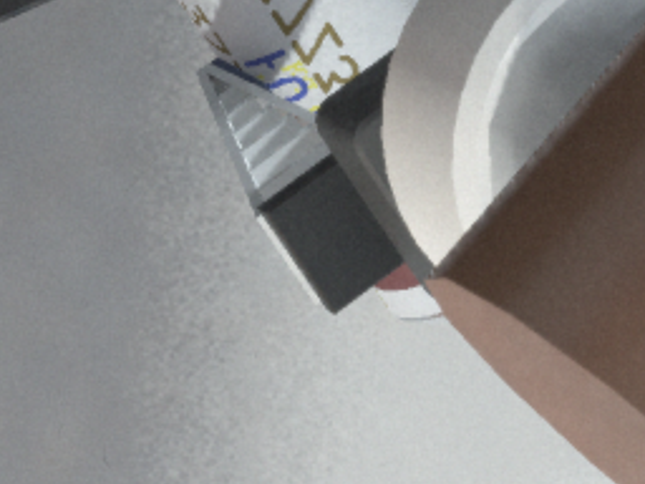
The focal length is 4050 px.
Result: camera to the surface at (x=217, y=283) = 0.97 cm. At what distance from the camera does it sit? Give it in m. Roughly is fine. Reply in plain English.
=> I think there's been a mix-up: it looks like 0.97 metres, not 0.97 cm.
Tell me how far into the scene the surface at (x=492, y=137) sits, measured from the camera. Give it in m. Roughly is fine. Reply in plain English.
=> It's roughly 0.64 metres from the lens.
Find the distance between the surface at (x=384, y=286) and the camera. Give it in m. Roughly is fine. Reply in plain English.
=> About 0.84 metres from the camera.
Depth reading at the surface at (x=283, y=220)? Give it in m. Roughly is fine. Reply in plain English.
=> About 0.71 metres.
